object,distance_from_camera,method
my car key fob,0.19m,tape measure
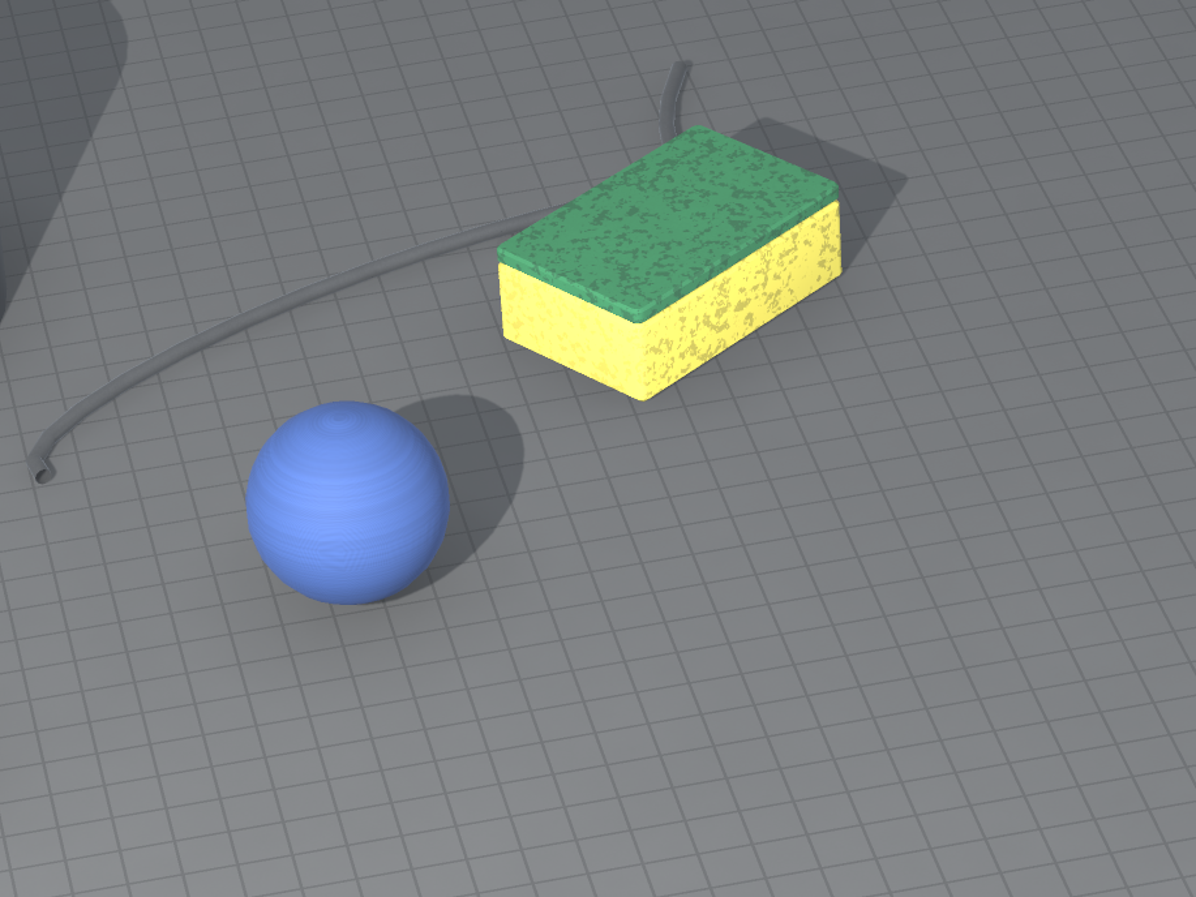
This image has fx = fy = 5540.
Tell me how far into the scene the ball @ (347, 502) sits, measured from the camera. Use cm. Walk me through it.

Real span ≈ 6.5 cm
Edge pixels: (276, 574), (419, 431)
Span in the image = √((419 - 276)² + (574 - 431)²) = 202 px
Depth = focal length × real span / span in the image = 5540 × 6.5 / 202 = 178.3 cm
